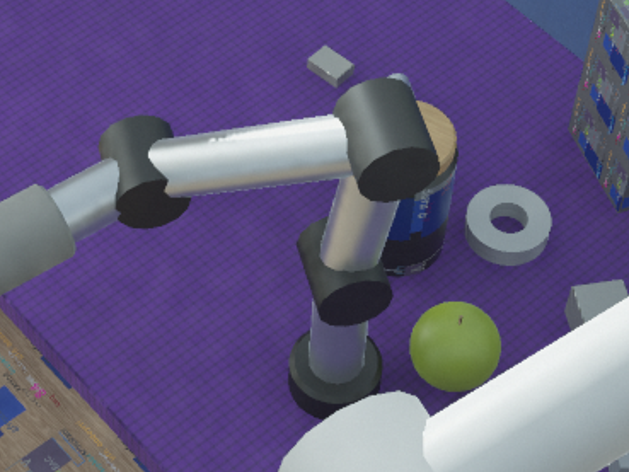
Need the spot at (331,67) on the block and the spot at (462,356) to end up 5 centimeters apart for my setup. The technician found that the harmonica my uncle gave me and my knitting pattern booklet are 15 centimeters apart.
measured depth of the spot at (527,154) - 148 centimeters
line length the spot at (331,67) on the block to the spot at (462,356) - 34 centimeters
